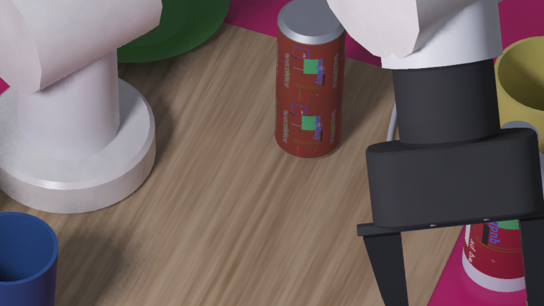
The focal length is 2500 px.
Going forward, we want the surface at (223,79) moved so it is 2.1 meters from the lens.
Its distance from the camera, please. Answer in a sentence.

In camera coordinates, the surface at (223,79) has a depth of 2.05 meters.

